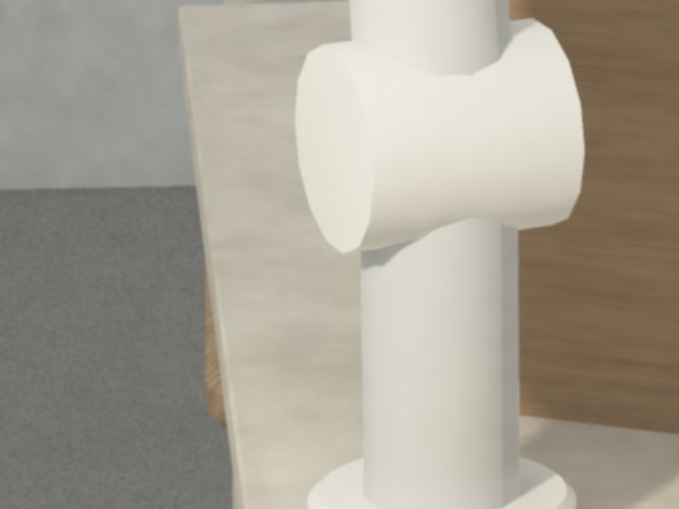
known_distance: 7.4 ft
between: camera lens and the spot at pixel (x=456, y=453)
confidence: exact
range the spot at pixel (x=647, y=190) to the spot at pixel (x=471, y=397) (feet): 0.6
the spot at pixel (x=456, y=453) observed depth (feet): 7.4
